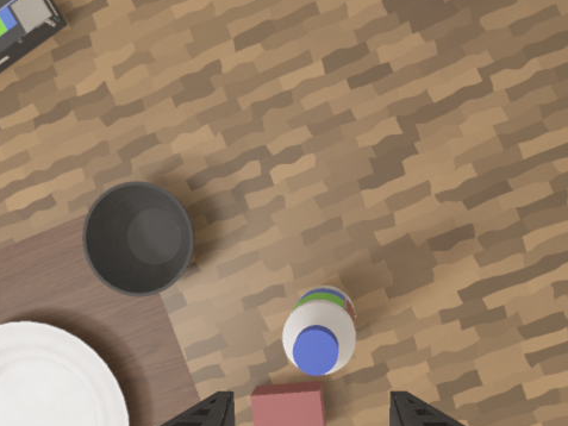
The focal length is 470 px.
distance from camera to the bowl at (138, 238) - 42.6 centimeters.
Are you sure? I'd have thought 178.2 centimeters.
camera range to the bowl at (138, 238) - 42.6 centimeters.
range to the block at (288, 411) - 38.9 centimeters.
